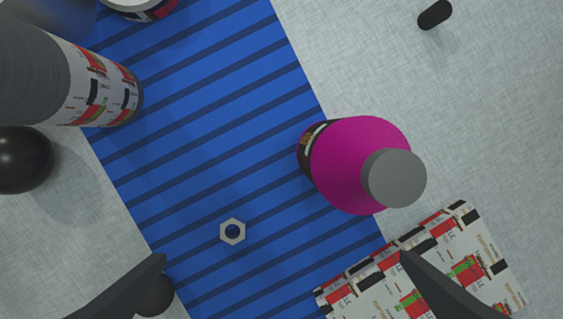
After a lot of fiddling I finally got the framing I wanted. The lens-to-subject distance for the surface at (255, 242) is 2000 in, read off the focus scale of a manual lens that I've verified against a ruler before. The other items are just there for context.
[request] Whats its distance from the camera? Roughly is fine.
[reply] It looks closer to 13 in, so I'd double-check that 2000 in.
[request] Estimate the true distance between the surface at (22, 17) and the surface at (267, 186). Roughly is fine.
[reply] 10 in
